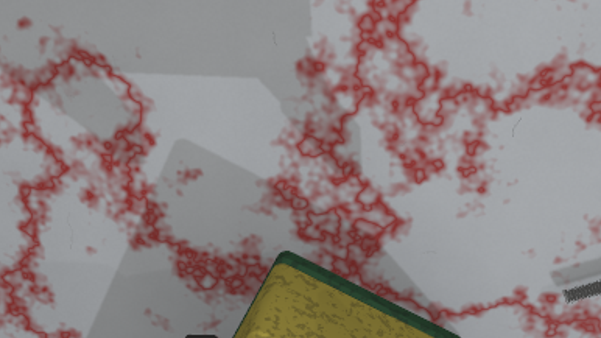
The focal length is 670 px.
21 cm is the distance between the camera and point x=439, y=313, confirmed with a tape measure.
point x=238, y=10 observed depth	18.5 cm
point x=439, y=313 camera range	21 cm
